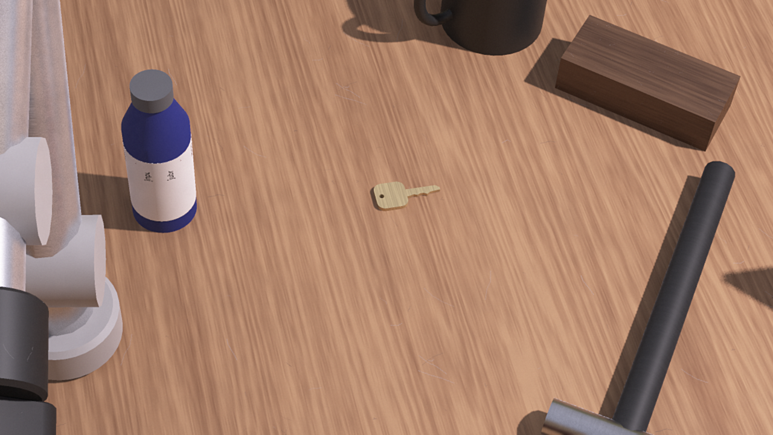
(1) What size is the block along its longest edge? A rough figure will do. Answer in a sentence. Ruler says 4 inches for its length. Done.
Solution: That's given as 4 inches.
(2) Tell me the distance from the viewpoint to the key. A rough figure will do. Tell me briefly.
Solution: 34 inches from the camera.
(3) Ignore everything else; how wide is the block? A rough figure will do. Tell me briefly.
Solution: 2 inches
